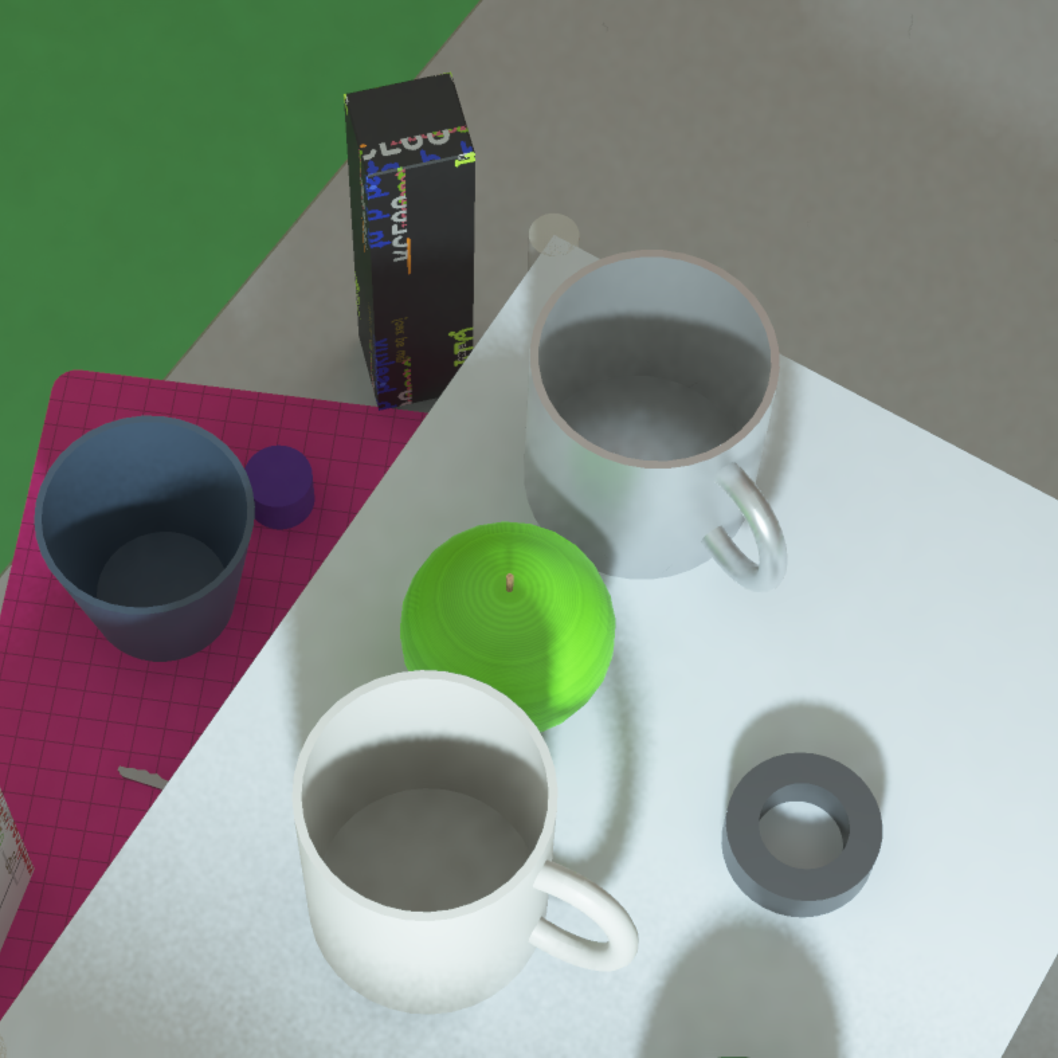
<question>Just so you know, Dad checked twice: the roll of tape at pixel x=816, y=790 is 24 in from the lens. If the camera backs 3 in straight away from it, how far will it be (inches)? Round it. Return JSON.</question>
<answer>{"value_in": 27}</answer>
